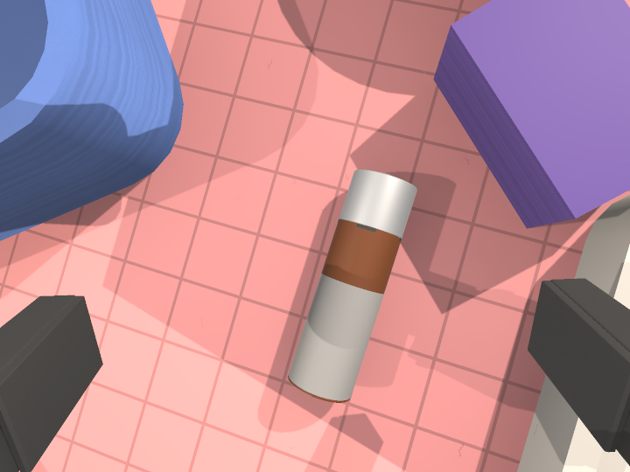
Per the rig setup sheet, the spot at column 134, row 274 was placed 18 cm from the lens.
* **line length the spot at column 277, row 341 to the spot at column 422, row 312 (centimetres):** 5.9
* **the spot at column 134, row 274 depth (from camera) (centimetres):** 18
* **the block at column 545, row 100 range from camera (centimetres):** 12.2
